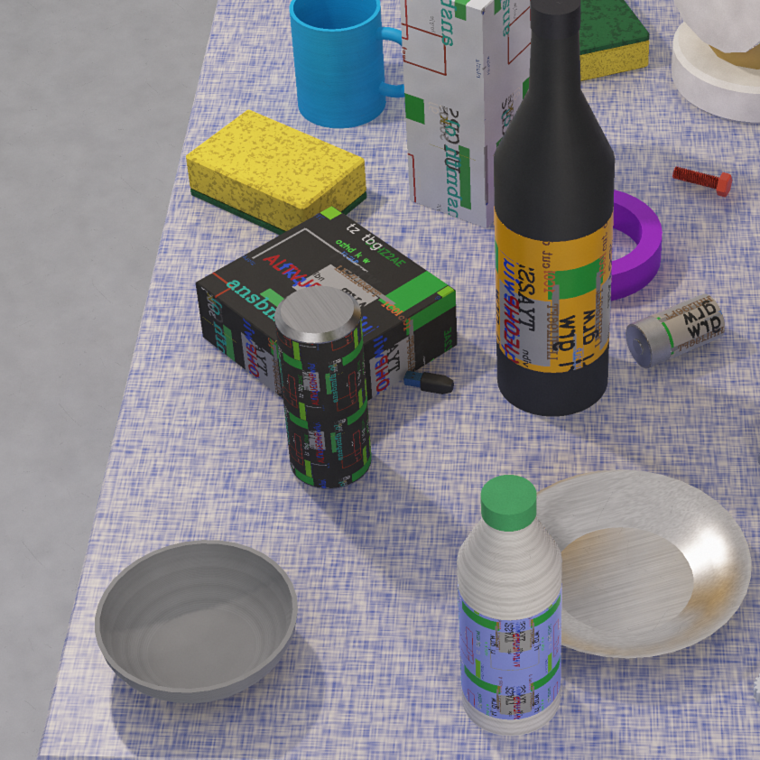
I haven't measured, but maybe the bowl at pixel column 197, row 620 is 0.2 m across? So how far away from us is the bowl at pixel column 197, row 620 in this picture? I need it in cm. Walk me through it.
True size ≈ 11.7 cm
Edge pixels: (95, 621), (295, 621)
Size in the image = 295 - 95 = 200 px
Focal length ≈ 2120 px
Depth = focal length * true size / size in the image = 2120 * 11.7 / 200 = 124.0 cm
